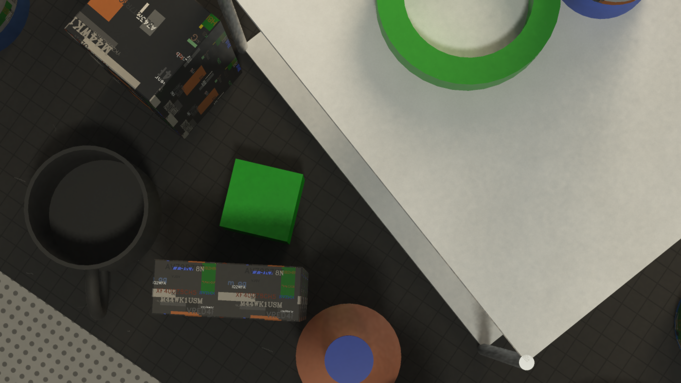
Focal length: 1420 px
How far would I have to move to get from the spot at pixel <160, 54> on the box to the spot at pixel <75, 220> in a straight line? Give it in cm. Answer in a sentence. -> That's roughly 23.7cm.
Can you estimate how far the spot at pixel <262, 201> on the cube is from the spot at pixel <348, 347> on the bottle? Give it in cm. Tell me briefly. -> Looks like 21cm.
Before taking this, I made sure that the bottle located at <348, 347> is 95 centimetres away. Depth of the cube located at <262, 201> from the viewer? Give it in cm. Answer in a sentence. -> The depth is 114.7cm.
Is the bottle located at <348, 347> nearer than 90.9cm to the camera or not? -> nope
